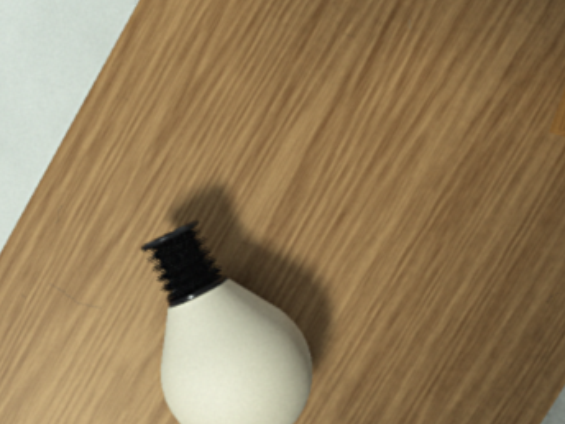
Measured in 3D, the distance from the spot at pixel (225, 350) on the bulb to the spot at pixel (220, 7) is 14.3 cm.
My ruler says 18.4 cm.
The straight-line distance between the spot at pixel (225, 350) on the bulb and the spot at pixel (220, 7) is 18.4 cm.
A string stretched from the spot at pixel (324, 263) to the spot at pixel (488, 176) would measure 9.9 cm.
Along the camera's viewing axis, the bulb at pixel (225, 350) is 36.6 cm out.
